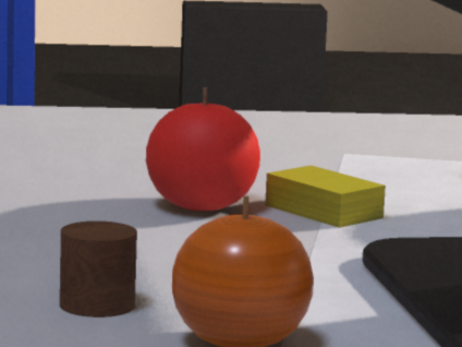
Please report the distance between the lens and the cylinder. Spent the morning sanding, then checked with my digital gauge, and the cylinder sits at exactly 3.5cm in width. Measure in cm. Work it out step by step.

Actual size = 3.5 cm, as given
Edge pixels: (60, 268), (135, 268)
Size in the image = 135 - 60 = 75 px
Focal length ≈ 1770 px
Distance = focal length · actual size / size in the image = 1770 · 3.5 / 75 = 82.6 cm
